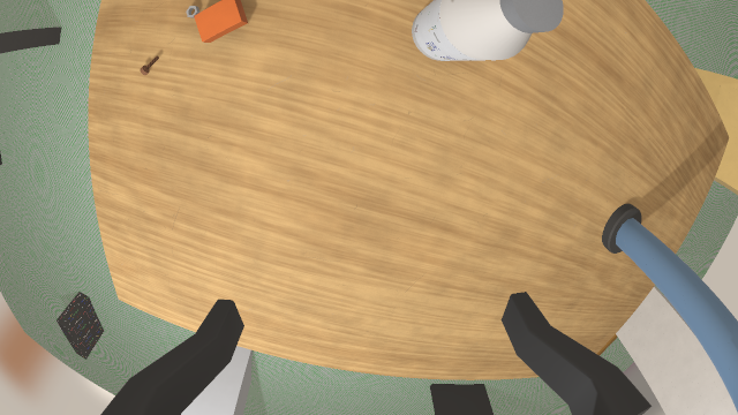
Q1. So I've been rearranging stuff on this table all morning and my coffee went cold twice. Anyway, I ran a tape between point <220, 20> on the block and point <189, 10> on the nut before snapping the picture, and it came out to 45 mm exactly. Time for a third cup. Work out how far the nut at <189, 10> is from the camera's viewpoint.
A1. 188 mm.

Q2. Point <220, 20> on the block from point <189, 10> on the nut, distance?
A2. 45 mm.

